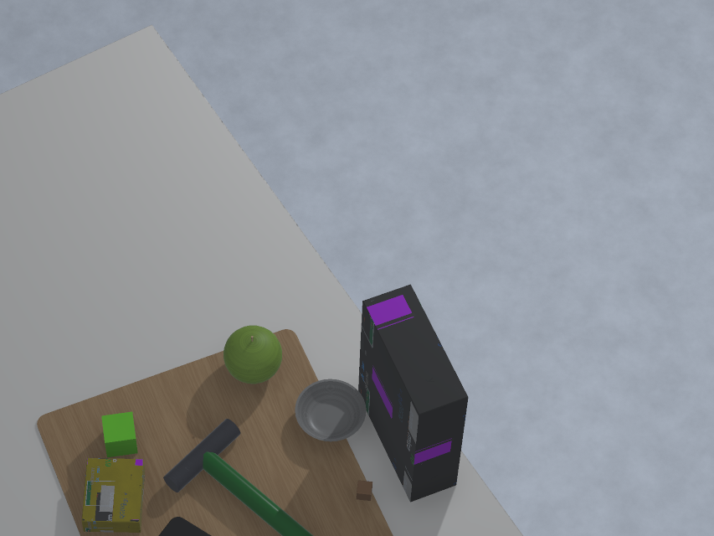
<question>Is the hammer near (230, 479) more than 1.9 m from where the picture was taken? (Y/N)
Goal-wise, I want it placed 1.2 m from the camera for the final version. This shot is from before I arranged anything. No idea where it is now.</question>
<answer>Y</answer>
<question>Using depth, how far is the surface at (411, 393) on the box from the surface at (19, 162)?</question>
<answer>0.74 m</answer>
